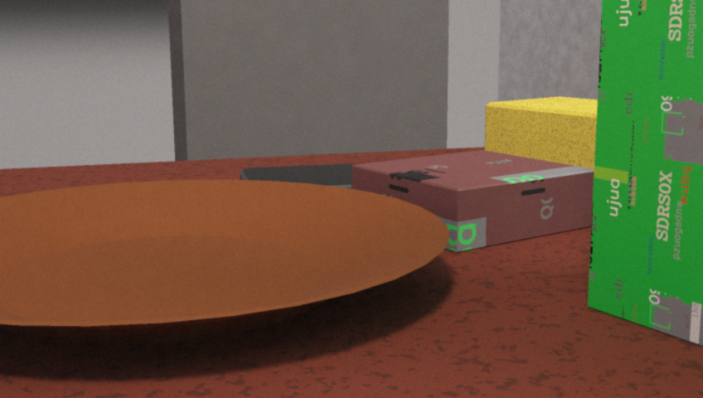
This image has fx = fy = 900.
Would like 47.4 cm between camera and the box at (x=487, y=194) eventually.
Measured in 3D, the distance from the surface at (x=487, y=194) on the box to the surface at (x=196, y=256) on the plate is 12.1 cm.
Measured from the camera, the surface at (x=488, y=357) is 25.8 cm away.
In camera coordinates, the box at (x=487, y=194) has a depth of 37.6 cm.
